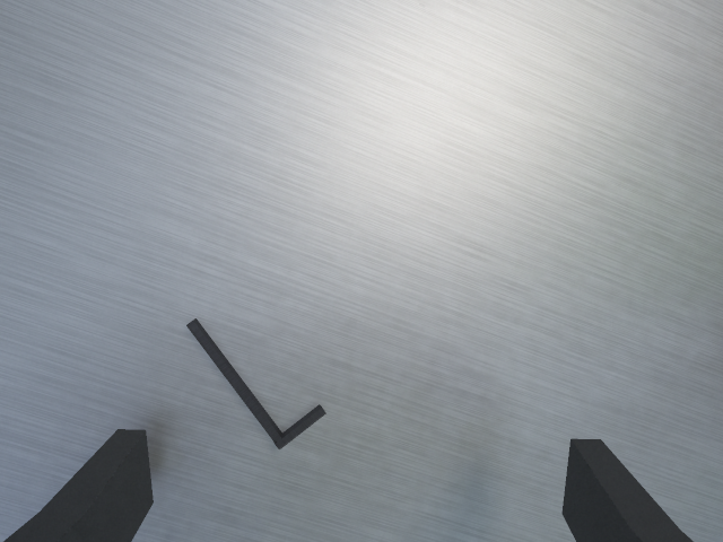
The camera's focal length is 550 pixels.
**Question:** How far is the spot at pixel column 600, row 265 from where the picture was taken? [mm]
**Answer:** That's 168 millimeters.

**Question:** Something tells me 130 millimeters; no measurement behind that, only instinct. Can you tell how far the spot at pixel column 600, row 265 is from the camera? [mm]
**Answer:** Its depth is about 168 millimeters.

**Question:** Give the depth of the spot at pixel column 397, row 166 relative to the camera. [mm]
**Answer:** Depth: 157 millimeters.

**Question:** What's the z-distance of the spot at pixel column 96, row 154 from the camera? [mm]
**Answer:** About 141 millimeters from the camera.

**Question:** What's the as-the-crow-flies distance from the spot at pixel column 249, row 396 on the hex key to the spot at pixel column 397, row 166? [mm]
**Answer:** My estimate is 76 millimeters.

